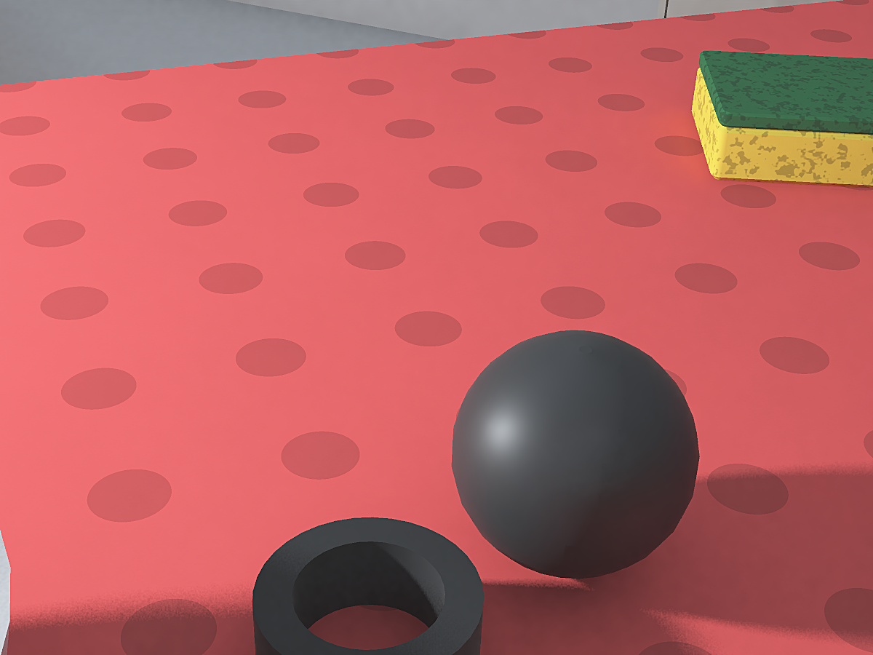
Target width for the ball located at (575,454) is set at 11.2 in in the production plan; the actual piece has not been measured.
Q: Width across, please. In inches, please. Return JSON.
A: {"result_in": 2.2}
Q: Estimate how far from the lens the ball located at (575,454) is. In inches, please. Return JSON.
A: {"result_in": 10.2}
